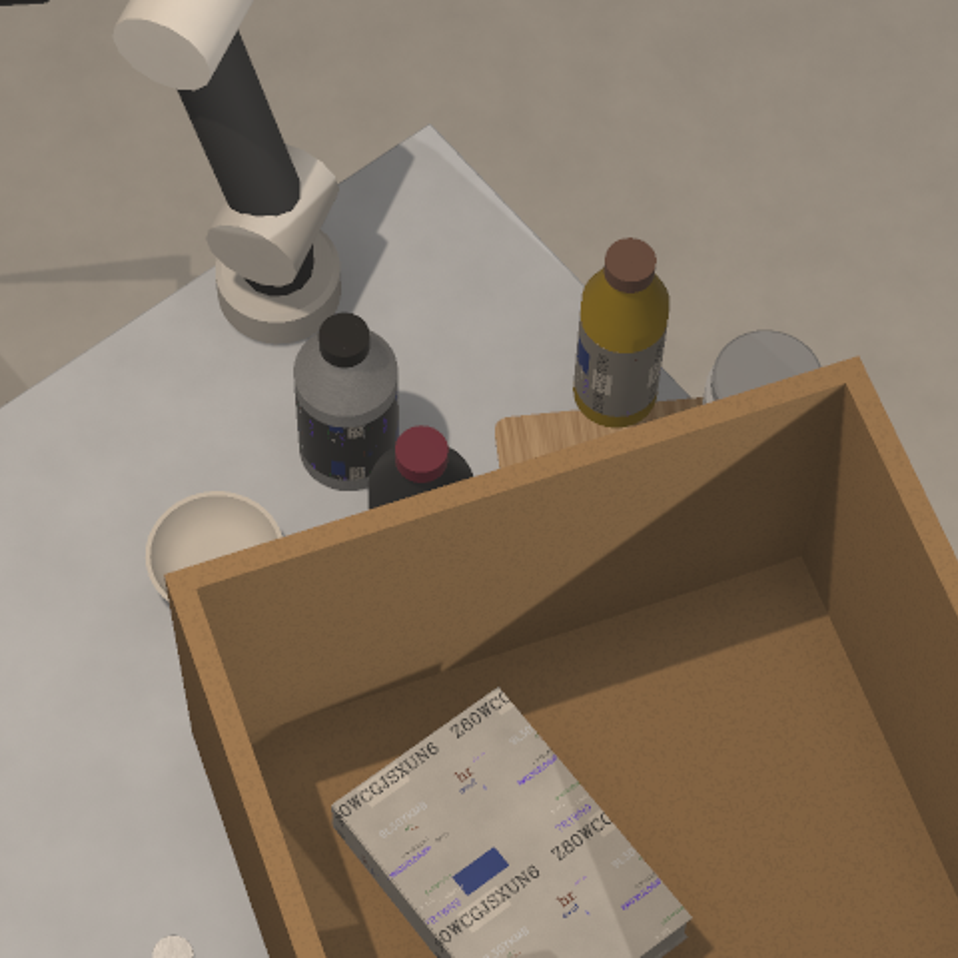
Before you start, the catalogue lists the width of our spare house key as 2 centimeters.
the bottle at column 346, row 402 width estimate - 6 centimeters.
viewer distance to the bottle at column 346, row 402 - 177 centimeters.
